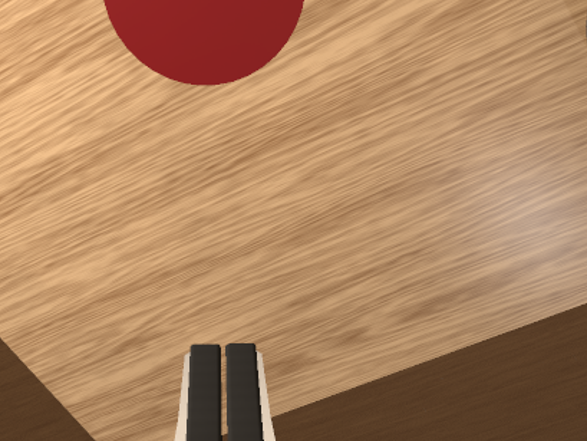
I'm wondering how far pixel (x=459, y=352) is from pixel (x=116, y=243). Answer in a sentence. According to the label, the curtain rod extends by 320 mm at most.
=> Between pixel (x=116, y=243) and pixel (x=459, y=352), the distance is 1458 mm.
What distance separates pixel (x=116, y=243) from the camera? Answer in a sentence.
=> Along the camera's viewing axis, pixel (x=116, y=243) is 396 mm out.
